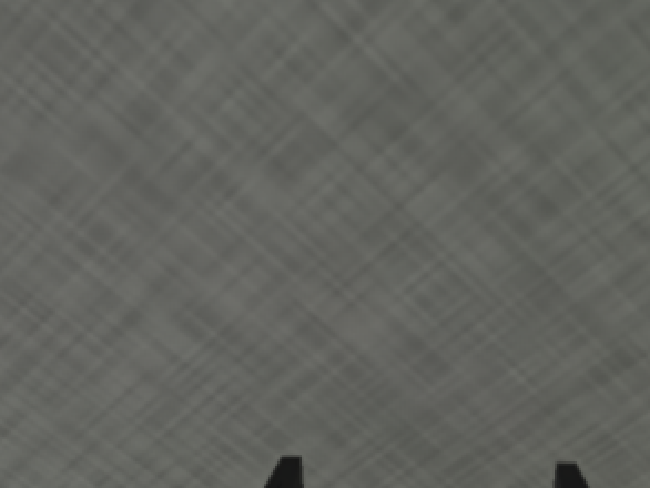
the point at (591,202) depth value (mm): 91
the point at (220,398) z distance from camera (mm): 111
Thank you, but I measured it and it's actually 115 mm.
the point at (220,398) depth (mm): 115
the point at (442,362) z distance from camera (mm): 107
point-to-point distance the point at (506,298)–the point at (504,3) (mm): 36
